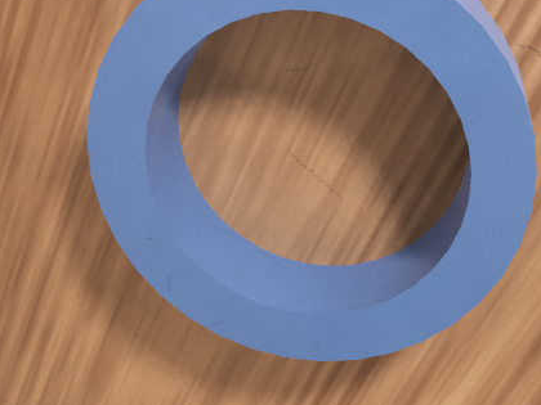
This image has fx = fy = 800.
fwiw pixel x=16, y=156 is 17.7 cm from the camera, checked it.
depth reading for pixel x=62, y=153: 17.4 cm
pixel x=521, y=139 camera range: 13.1 cm
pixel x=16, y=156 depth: 17.7 cm
